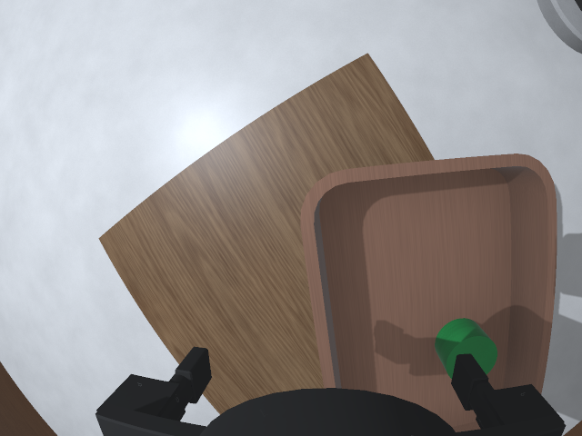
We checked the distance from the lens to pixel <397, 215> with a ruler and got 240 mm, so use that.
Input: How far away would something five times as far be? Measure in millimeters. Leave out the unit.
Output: 1200
